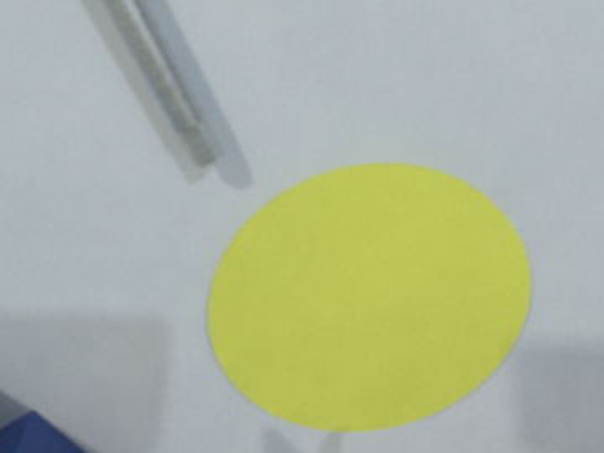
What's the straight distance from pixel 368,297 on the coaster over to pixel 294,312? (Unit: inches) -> 0.9 inches
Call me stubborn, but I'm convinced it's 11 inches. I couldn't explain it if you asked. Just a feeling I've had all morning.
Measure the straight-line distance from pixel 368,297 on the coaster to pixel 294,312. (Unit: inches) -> 0.9 inches
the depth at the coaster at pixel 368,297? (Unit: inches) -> 6.8 inches
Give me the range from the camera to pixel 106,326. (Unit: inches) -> 6.8 inches
